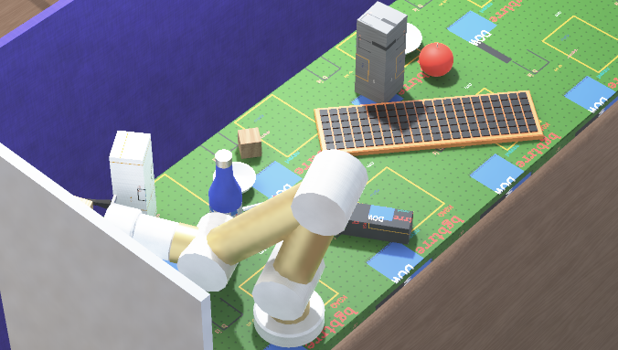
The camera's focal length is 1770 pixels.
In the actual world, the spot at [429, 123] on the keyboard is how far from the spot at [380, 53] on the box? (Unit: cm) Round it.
roughly 17 centimetres
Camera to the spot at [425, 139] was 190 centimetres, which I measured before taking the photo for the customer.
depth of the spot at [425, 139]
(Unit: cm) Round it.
190 centimetres, going by the figure you gave.
